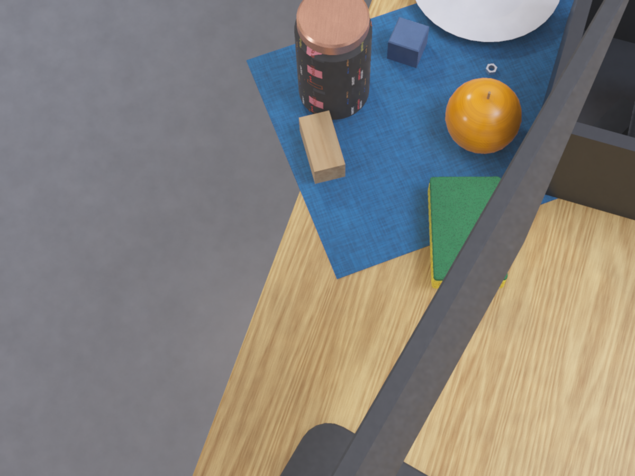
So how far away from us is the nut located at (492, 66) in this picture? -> 1017mm
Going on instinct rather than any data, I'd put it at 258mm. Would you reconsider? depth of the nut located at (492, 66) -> 1017mm
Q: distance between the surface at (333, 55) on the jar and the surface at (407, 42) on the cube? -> 127mm
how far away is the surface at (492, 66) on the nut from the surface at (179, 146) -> 1020mm
